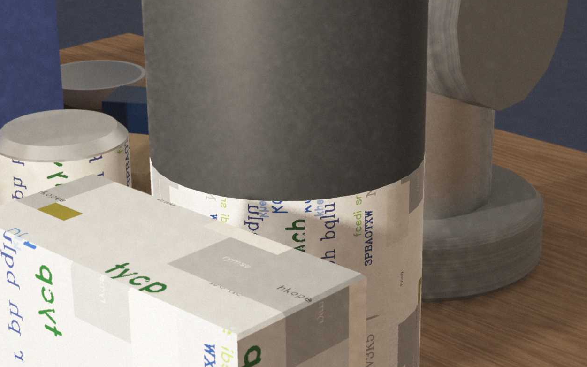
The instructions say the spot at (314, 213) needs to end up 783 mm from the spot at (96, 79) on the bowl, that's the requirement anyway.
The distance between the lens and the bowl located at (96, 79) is 1007 mm.
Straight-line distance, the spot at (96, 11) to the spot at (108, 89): 4214 mm.
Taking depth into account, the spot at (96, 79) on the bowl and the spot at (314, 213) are 651 mm apart.
